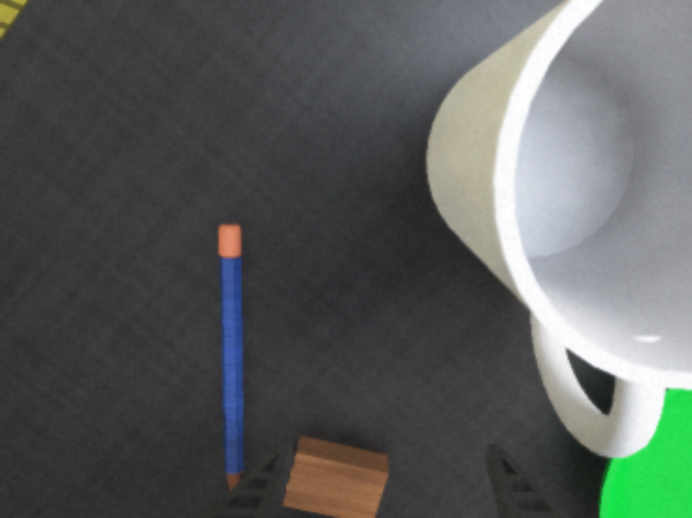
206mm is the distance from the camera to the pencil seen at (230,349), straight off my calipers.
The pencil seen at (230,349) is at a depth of 206mm.
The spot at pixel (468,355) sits 210mm from the camera.
